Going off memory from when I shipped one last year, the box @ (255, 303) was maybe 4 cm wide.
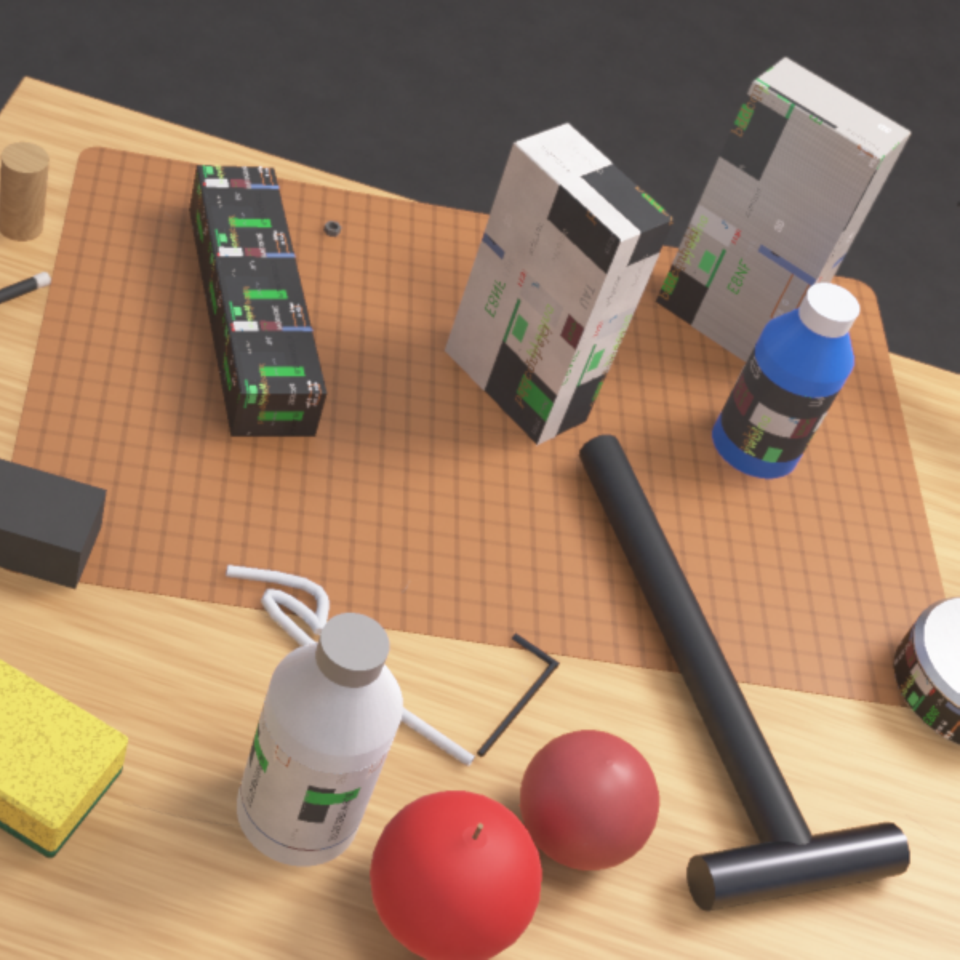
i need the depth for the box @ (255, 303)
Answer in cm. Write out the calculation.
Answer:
Physical size: about 5.6 cm
Edges: (209, 309), (303, 292)
Size in pixels = sqrt((303 - 209)^2 + (309 - 292)^2) = 96 px
Focal length: about 1790 px
Distance from the camera = focal length * physical size / size in pixels = 1790 * 5.6 / 96 = 104.4 cm
